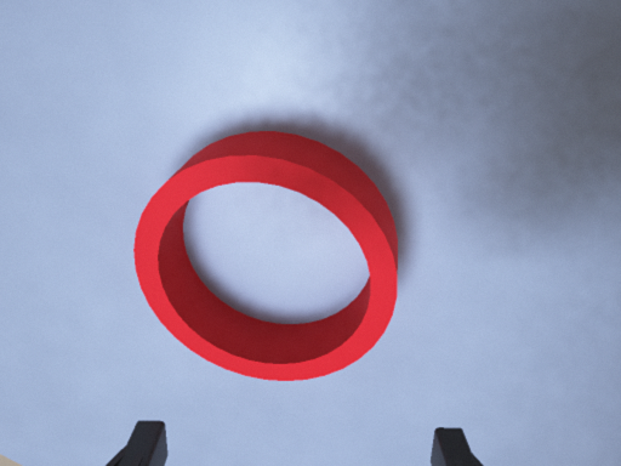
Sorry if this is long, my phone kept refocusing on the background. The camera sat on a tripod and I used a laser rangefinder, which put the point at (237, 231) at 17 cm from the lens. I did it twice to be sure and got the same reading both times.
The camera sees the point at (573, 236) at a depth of 15.2 cm.
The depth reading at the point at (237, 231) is 17 cm.
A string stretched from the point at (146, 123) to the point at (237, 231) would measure 4.5 cm.
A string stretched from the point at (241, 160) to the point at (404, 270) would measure 6.7 cm.
